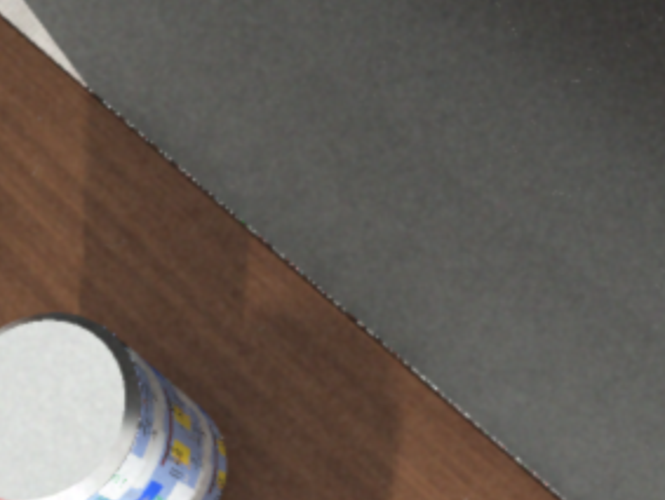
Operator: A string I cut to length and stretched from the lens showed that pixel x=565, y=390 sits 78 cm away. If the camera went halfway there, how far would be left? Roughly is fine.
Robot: 39 cm
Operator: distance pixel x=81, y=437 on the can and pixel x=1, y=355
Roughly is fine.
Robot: 4 cm
